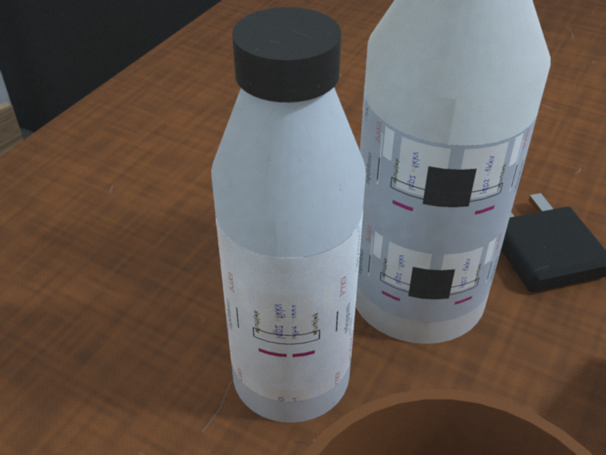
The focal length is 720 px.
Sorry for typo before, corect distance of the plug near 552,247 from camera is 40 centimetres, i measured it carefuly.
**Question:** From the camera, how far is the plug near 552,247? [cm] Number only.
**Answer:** 40

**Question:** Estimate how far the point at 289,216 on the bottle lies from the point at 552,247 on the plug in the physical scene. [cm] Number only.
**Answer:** 21

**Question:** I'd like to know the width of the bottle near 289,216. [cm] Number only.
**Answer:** 6

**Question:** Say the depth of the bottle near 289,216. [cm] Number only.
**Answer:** 25

